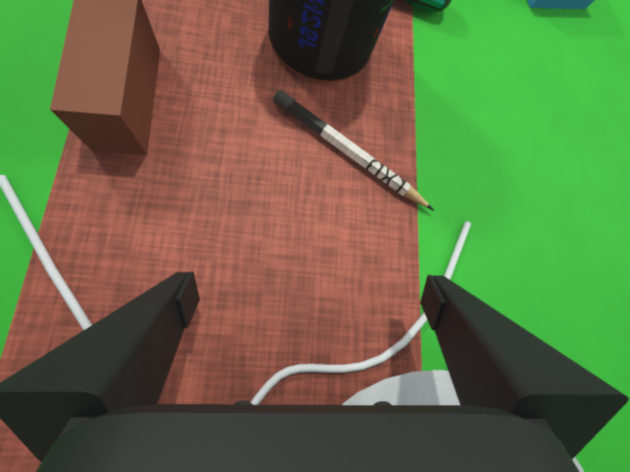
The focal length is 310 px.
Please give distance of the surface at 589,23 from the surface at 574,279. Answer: 24.2 centimeters.
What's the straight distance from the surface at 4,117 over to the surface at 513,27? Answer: 36.6 centimeters.
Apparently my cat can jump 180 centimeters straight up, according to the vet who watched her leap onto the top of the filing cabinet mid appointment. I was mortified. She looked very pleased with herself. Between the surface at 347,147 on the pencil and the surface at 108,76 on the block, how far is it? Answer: 13 centimeters.
